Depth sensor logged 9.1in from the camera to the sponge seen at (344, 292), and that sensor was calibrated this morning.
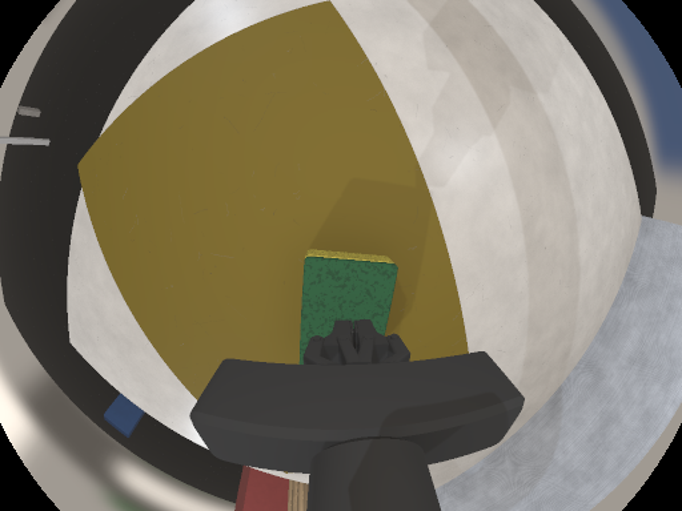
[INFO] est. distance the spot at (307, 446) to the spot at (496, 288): 12.8in.
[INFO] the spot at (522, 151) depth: 9.7in.
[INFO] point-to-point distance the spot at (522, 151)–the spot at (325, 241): 12.2in.
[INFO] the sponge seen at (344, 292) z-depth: 9.1in.
